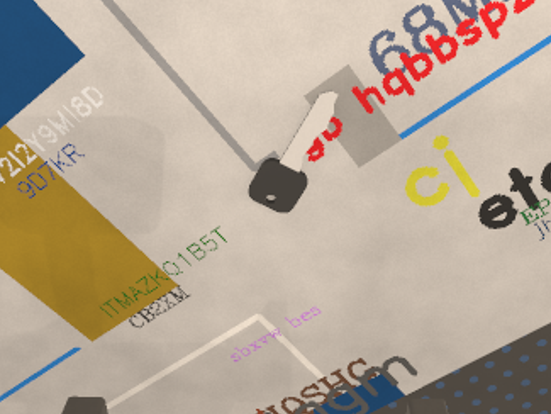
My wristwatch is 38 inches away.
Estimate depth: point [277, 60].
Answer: 8.8 inches
